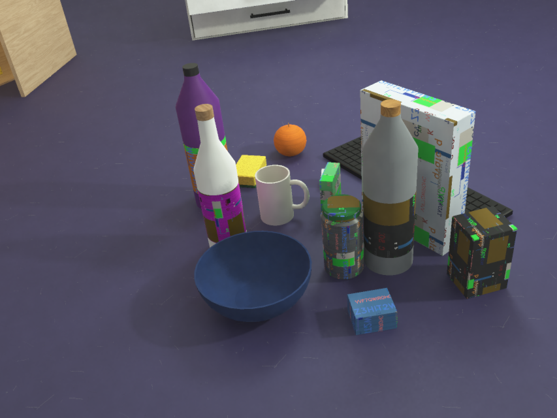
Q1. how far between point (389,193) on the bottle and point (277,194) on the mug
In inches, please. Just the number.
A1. 10.9

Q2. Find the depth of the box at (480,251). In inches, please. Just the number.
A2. 35.4

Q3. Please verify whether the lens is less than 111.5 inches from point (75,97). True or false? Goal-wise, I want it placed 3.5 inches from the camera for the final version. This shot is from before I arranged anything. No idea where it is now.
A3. True.

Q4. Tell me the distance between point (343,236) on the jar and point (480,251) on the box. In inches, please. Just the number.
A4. 8.6

